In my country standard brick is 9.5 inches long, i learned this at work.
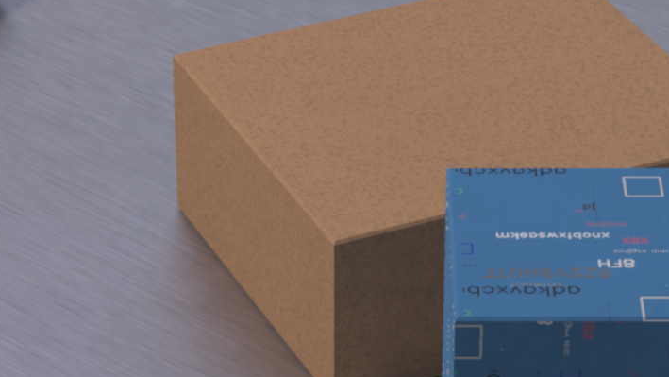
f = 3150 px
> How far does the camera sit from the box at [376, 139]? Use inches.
34.5 inches
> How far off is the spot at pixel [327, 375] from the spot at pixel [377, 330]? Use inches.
0.8 inches
